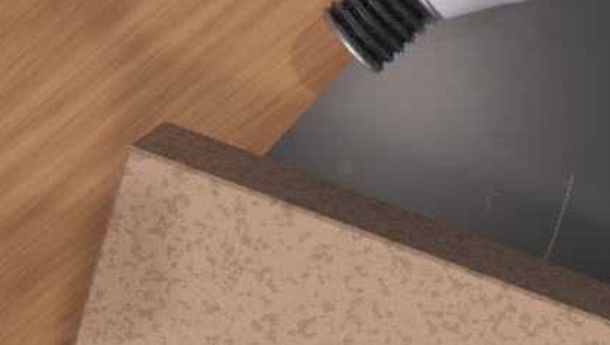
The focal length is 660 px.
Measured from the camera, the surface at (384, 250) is 5.3 inches away.
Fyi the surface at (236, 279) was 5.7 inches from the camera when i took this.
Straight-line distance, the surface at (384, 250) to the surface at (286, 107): 1.6 inches.
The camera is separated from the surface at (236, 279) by 5.7 inches.
